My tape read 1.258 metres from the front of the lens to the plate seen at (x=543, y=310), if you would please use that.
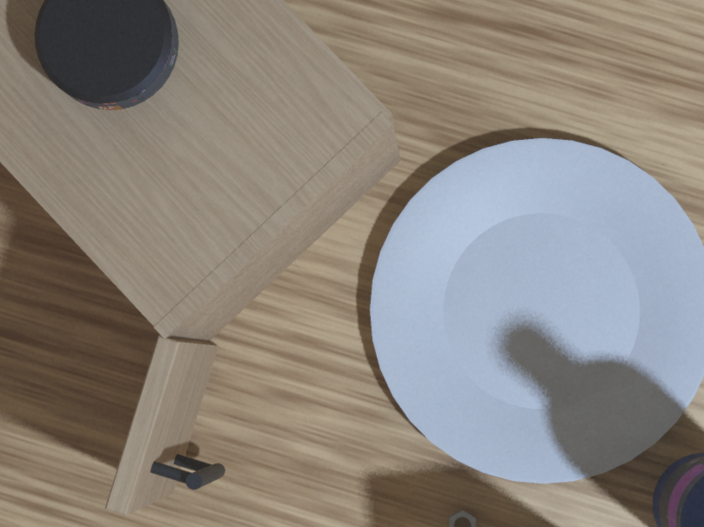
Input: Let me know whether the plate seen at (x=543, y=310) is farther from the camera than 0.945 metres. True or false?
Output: true
